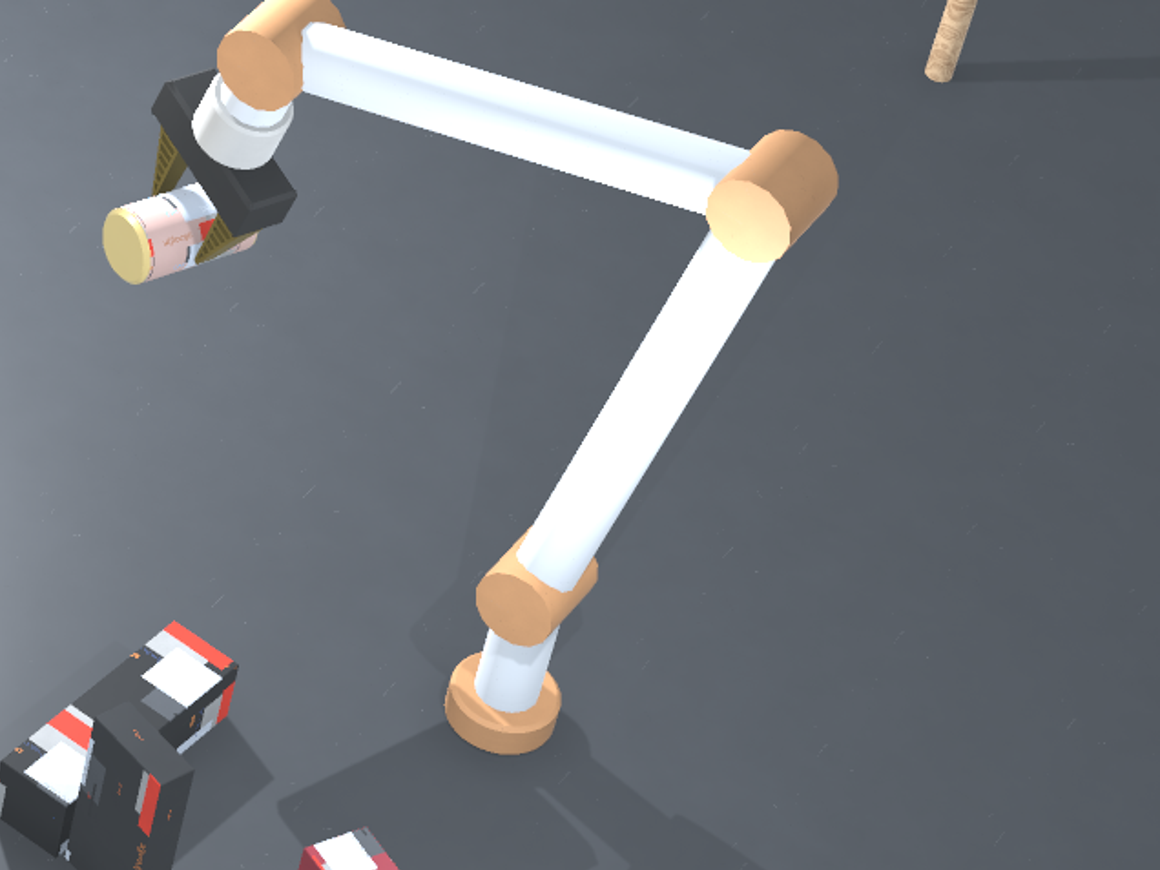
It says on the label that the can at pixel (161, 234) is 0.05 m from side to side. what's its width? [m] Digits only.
0.05
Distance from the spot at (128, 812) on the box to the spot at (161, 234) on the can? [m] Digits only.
0.39
